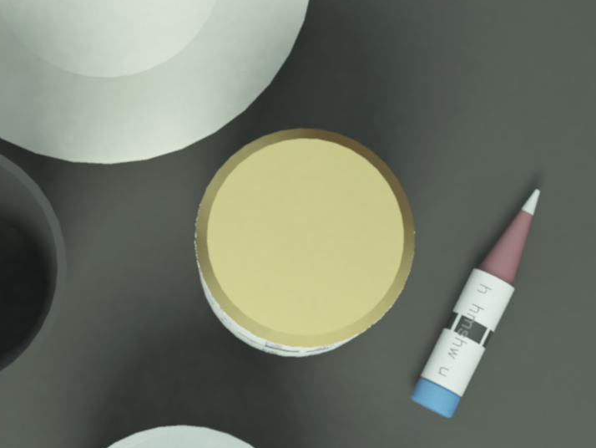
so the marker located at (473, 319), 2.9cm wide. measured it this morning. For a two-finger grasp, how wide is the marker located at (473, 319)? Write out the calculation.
Real span ≈ 2.9 cm (given)
Answer: 2.9 cm
